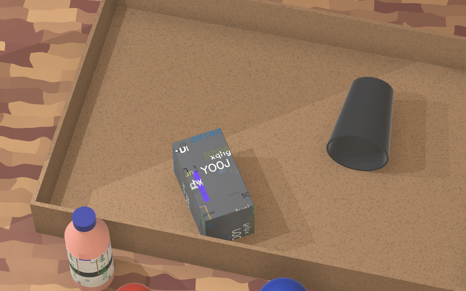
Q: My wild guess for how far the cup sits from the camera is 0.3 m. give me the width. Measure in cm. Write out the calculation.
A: Distance from the camera ≈ 233.9 cm
Edges: (336, 121), (391, 125)
Size in the image = √((391 − 336)² + (125 − 121)²) = 55 px
Focal length ≈ 1710 px
Real size = distance from the camera × size in the image / focal length = 233.9 × 55 / 1710 = 7.5 cm
